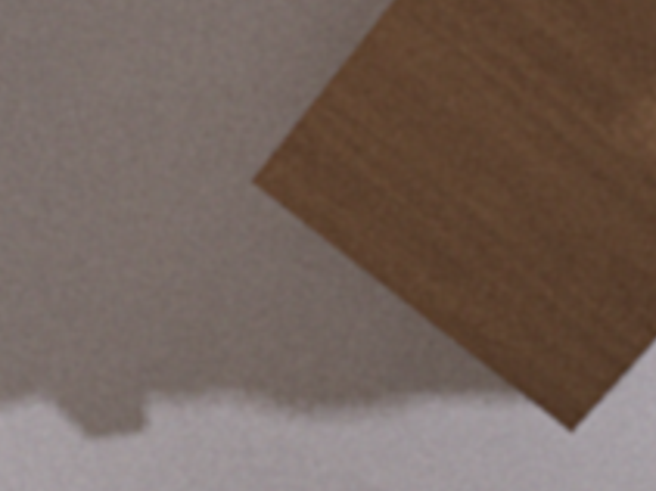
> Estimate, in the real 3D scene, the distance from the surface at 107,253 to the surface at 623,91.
96 millimetres.
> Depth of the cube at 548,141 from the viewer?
163 millimetres.
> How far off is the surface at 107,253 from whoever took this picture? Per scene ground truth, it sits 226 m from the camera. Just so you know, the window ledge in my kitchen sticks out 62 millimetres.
It looks closer to 226 millimetres, so I'd double-check that 226 m.
